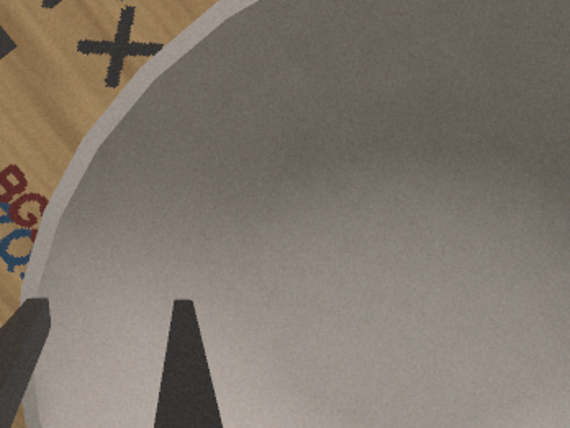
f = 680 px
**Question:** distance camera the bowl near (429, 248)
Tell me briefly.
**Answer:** It's about 16.4 cm away.

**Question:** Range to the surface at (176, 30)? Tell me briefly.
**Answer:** Maybe 14.1 cm.

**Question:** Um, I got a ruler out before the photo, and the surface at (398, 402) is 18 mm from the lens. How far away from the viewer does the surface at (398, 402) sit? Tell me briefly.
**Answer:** About 18.3 cm, going by the photo. Is 18 mm a typo?

